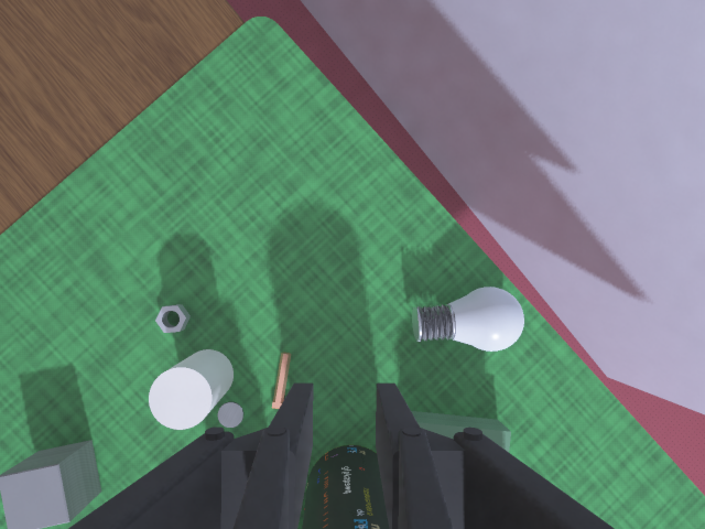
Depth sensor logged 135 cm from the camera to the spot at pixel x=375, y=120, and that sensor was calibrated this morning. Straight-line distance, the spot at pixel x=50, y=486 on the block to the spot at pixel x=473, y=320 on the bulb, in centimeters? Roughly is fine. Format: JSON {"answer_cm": 35}
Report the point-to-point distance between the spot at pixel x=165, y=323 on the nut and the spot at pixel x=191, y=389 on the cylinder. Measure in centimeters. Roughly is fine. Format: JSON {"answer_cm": 8}
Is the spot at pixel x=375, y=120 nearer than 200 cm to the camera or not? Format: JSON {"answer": true}
